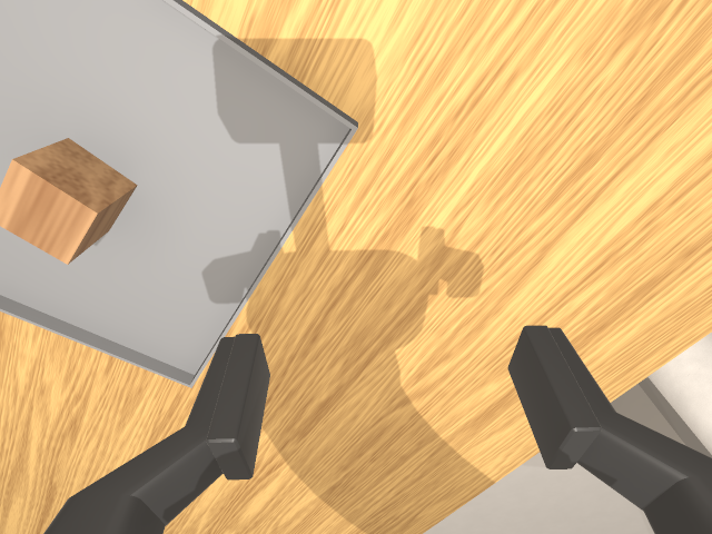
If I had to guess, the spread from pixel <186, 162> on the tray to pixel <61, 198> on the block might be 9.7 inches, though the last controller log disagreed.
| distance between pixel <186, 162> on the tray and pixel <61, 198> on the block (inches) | 2.3 |
